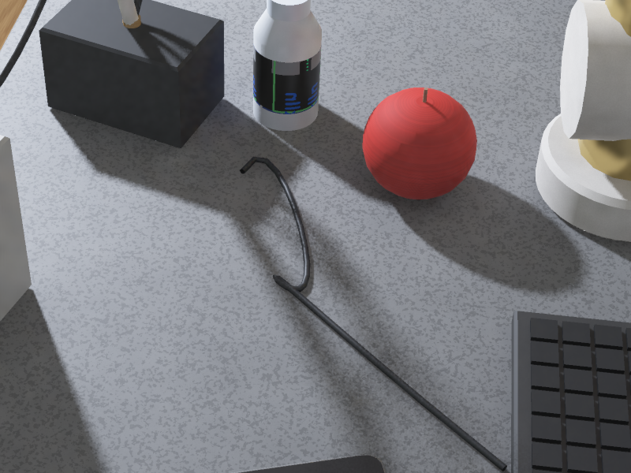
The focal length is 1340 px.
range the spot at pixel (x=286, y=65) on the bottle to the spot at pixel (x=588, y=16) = 8.3 inches
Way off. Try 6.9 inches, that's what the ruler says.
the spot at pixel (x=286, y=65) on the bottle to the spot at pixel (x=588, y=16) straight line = 6.9 inches
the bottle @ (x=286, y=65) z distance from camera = 30.1 inches
